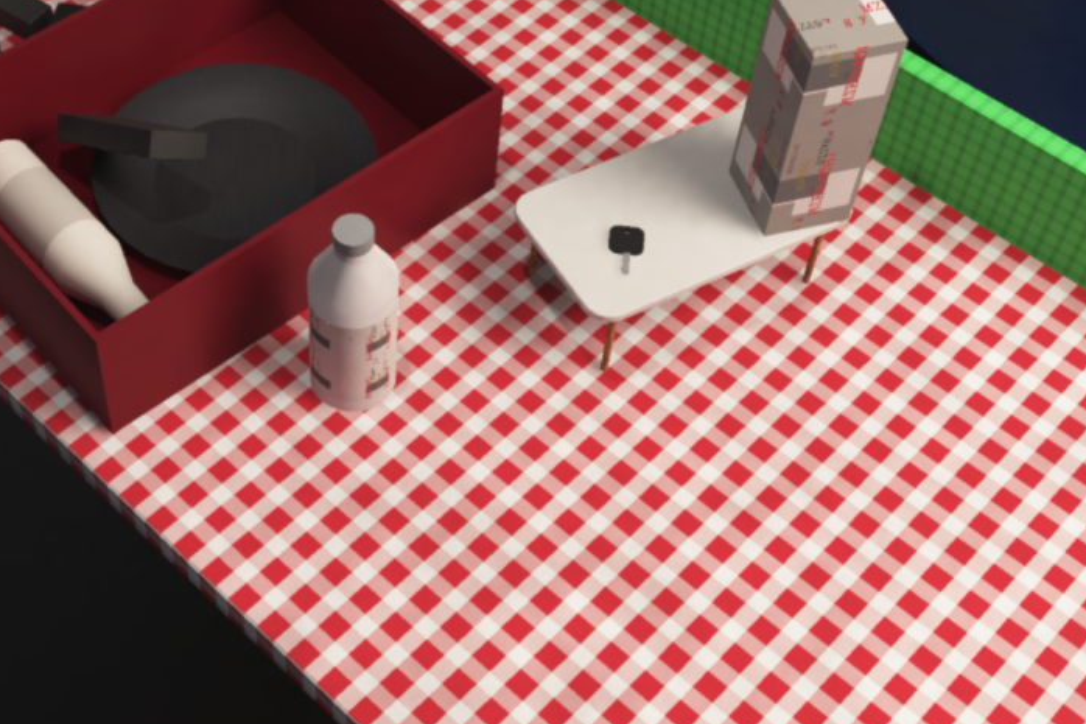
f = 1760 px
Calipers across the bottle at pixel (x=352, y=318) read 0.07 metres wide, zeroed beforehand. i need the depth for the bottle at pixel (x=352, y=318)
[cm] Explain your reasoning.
Actual span = 7.0 cm, as given
Endpoints: (308, 312), (397, 312)
Span in pixels = 397 - 308 = 89 px
Depth = focal length * actual span / span in pixels = 1760 * 7.0 / 89 = 138.4 cm
